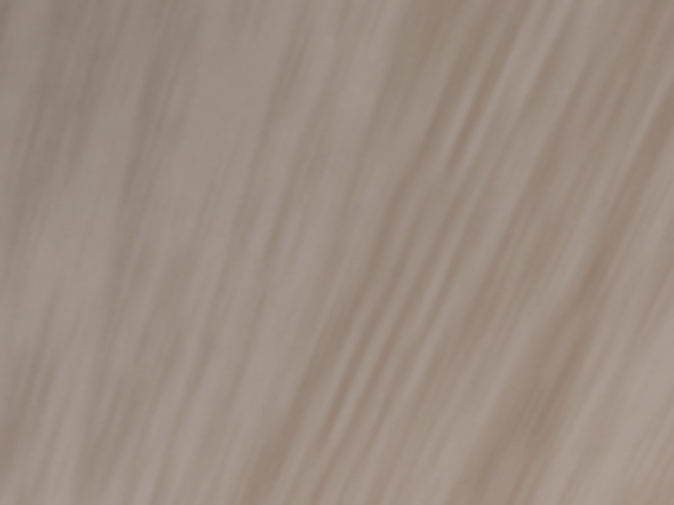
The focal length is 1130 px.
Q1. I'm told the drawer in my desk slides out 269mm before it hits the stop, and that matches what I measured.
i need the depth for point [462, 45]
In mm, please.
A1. 299

